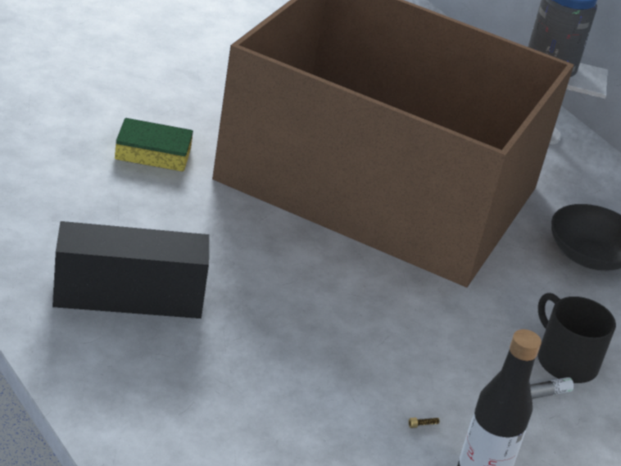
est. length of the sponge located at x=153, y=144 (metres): 0.1
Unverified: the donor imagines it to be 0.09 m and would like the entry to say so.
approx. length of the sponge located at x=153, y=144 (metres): 0.1
